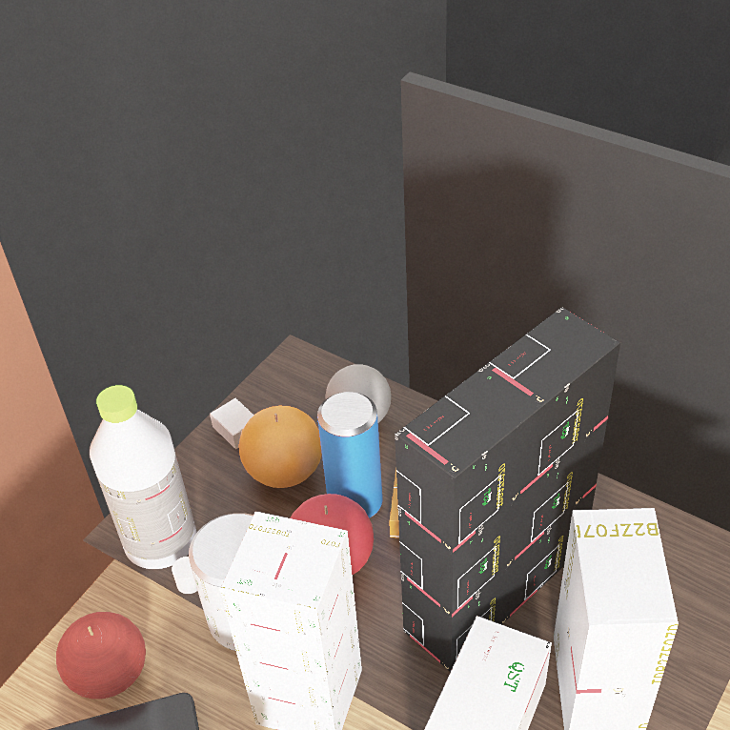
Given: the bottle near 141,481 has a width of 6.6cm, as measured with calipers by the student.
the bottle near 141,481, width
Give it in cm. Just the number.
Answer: 6.6
